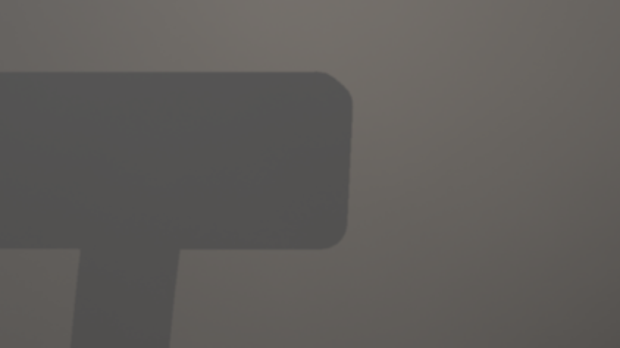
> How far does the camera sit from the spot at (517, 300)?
About 13.1 centimetres
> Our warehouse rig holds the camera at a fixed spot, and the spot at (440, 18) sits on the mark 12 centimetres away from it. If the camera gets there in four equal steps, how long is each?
3 centimetres
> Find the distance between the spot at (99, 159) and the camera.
About 11.9 centimetres
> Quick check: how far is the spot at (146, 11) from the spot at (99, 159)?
About 2.9 centimetres
